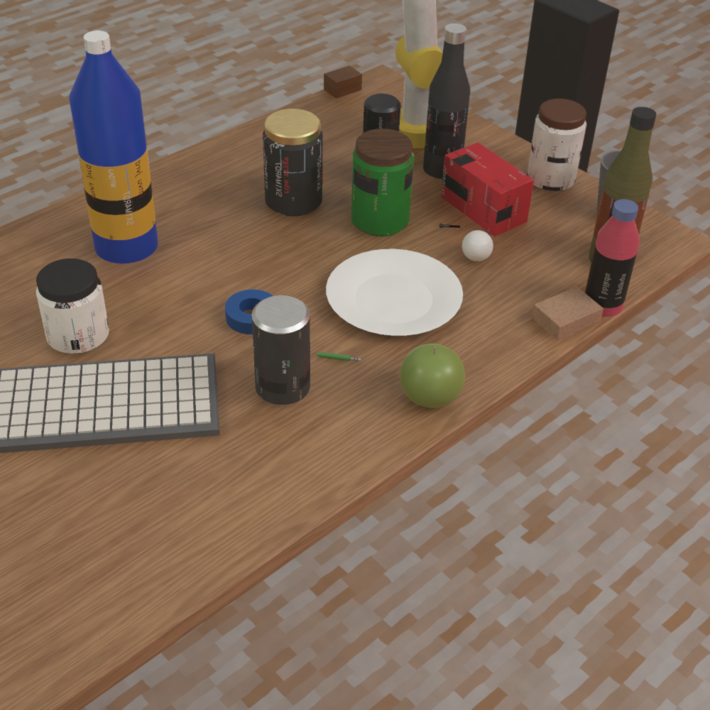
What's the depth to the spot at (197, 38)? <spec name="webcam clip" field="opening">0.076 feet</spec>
Close to 12.2 feet.
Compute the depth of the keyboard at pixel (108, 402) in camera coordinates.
Estimated at 4.1 feet.
